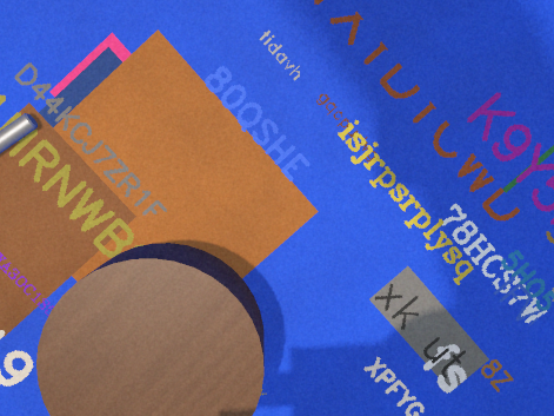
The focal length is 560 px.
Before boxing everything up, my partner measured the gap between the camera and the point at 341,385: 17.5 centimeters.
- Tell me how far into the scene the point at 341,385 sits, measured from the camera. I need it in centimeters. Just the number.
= 17.5
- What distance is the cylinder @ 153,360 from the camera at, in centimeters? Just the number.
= 14.8
